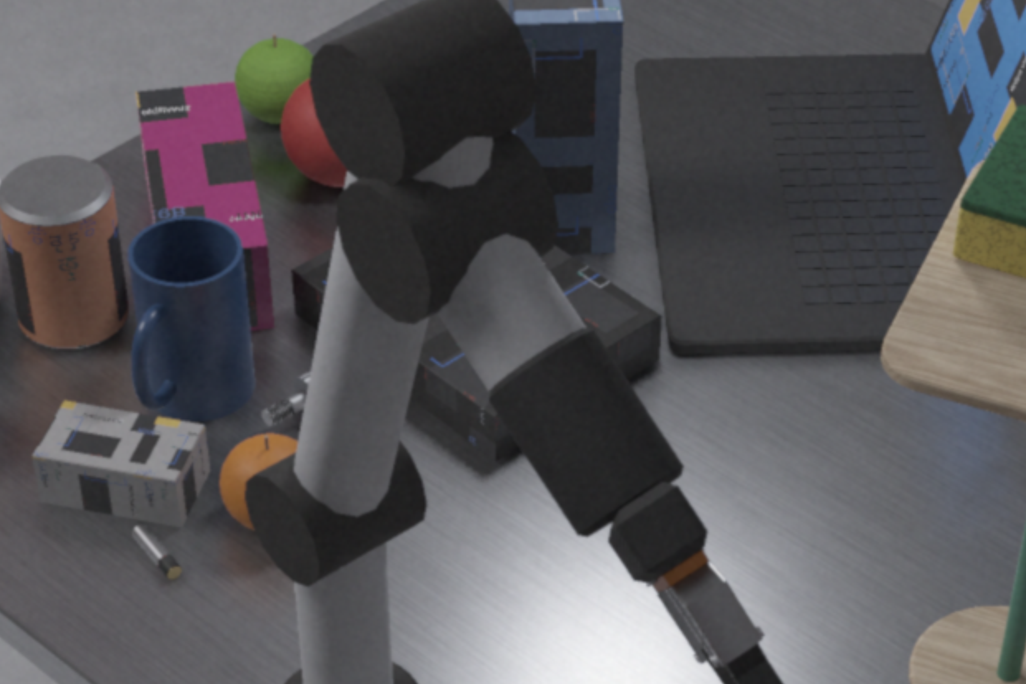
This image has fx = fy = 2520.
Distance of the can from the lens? roughly 1.61m
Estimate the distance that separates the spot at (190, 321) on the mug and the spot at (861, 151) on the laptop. roughly 0.54m
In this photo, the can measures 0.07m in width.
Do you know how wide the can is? 0.07m
